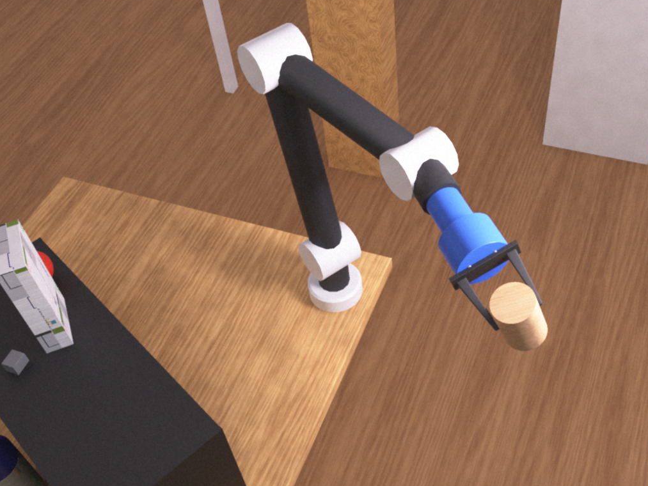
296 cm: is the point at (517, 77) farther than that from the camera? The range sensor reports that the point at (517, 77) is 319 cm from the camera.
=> yes
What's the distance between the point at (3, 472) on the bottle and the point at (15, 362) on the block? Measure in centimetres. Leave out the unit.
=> 17
